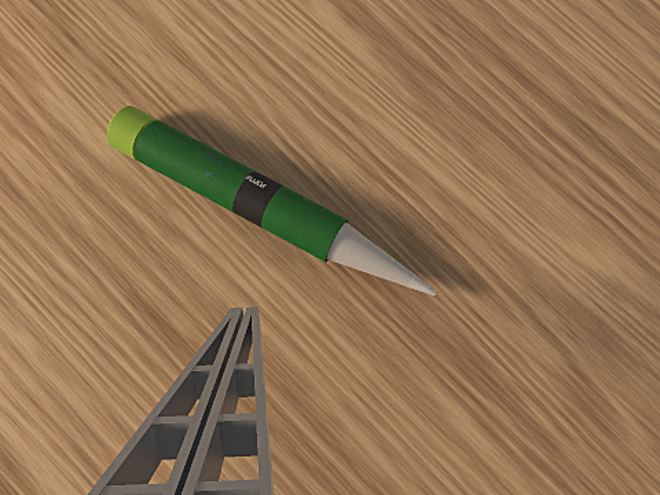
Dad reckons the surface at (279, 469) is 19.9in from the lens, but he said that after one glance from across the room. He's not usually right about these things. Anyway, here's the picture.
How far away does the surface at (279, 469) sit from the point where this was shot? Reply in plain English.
The camera sees the surface at (279, 469) at a depth of 7in.
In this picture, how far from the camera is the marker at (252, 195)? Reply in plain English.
The camera is separated from the marker at (252, 195) by 6.8in.
